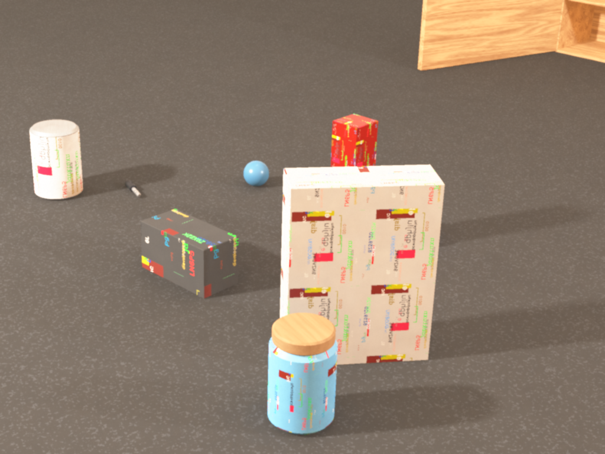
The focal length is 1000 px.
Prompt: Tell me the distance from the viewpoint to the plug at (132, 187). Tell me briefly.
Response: About 1593 mm.

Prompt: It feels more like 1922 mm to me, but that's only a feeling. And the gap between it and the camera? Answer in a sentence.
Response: I'd say 1593 mm.

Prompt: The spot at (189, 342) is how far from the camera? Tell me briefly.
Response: Close to 1184 mm.

